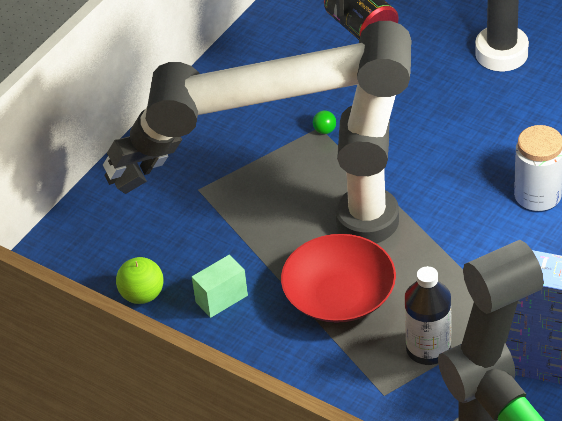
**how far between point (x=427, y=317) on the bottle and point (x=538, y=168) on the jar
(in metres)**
roughly 0.35 meters

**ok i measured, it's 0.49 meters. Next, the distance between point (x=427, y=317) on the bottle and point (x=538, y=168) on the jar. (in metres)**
0.49 meters

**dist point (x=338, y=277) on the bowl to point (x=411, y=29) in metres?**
roughly 0.83 meters

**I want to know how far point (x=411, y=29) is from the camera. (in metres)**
roughly 4.55 meters

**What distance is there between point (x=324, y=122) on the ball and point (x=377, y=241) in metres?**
roughly 0.36 meters

